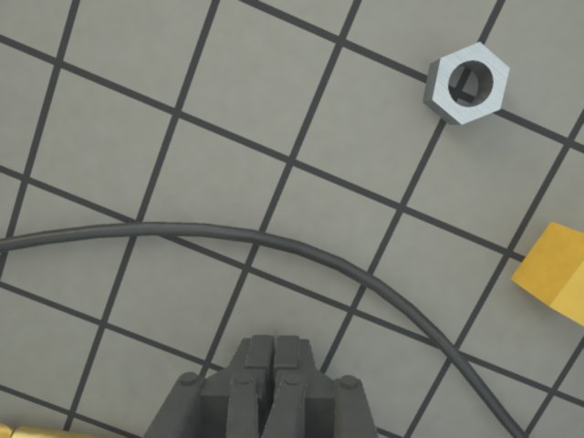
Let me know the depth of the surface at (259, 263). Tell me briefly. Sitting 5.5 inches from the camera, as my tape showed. The camera is 5.5 inches from the surface at (259, 263).
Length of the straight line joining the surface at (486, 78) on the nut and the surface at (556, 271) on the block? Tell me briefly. Straight line: 2.3 inches.
